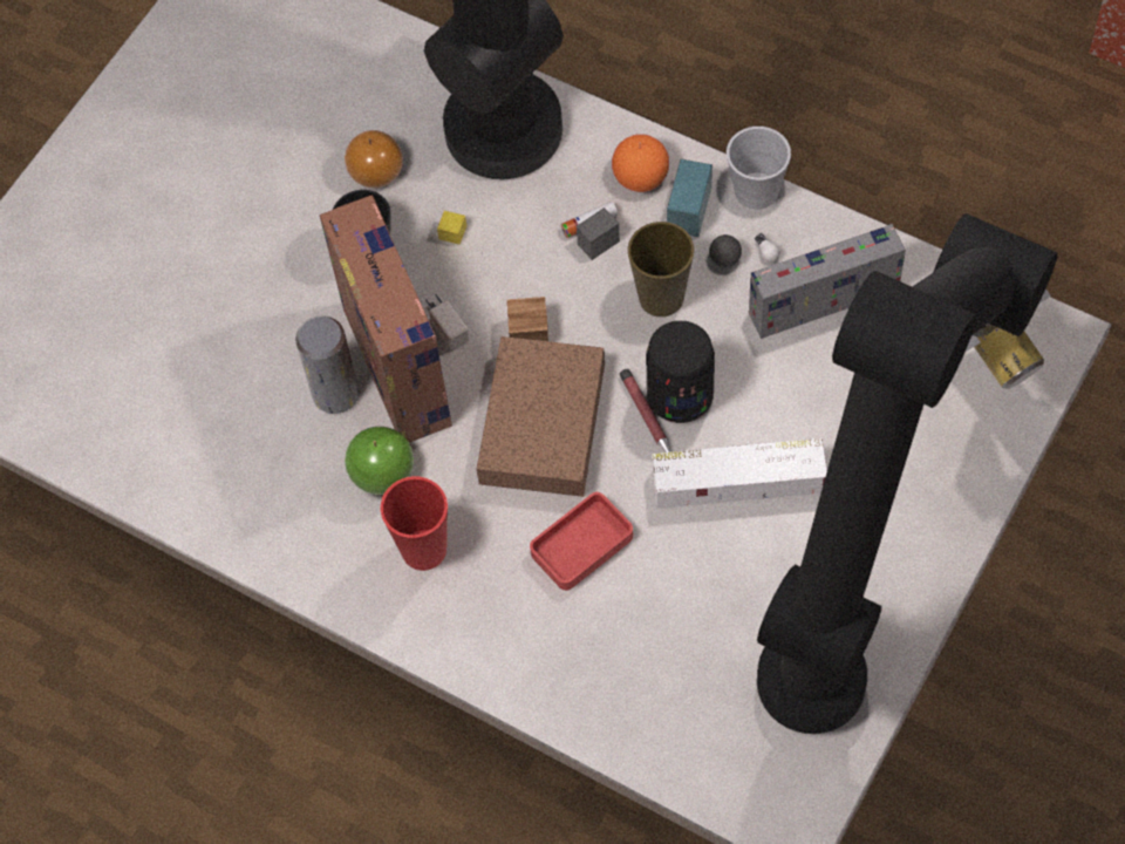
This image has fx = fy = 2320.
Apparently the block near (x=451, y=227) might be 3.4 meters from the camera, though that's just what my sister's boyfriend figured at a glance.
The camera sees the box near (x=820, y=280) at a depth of 2.53 meters.
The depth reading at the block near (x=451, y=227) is 2.65 meters.
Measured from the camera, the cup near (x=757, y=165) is 2.68 meters away.
